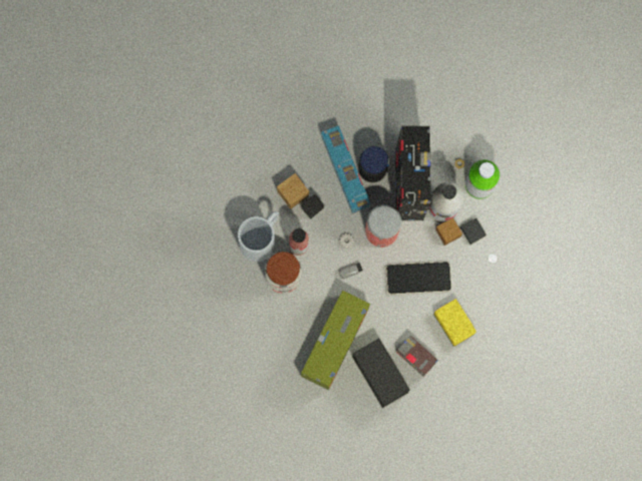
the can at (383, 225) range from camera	3.93 m
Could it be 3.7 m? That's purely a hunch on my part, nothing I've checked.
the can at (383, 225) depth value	3.93 m
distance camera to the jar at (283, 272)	3.92 m
